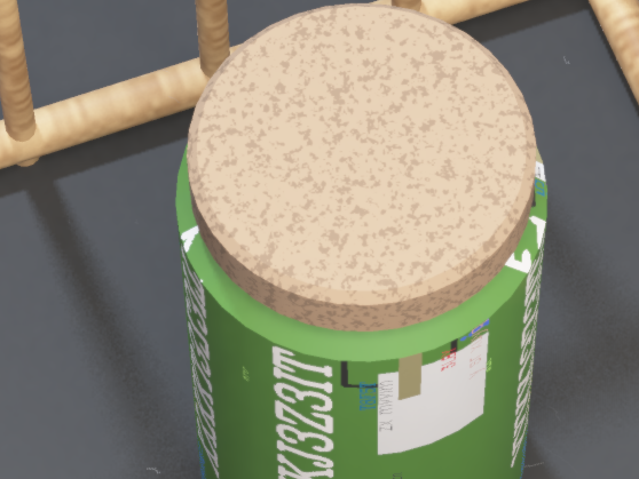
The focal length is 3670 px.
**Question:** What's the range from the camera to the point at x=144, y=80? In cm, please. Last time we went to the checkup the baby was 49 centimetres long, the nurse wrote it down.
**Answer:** Around 87.4 centimeters.

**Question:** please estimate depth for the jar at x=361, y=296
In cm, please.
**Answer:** Around 69.9 centimeters.

